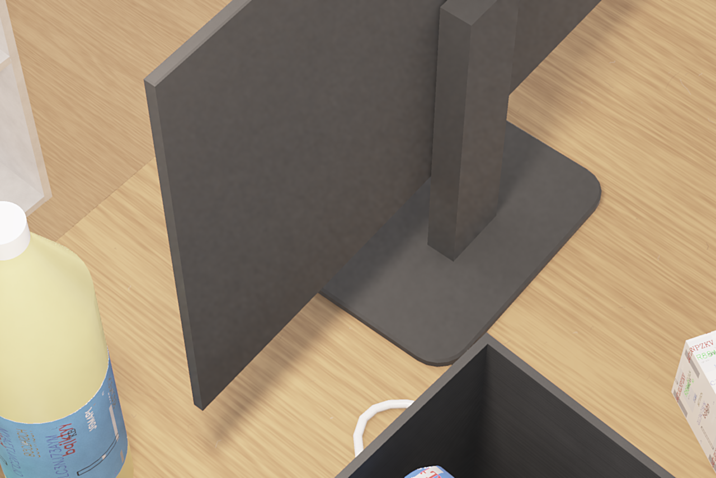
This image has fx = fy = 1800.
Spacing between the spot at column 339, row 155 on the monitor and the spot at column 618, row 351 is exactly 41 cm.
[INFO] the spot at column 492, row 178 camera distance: 180.4 cm
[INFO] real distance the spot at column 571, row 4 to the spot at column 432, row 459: 54.1 cm
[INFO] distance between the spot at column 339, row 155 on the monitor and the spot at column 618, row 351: 41 cm
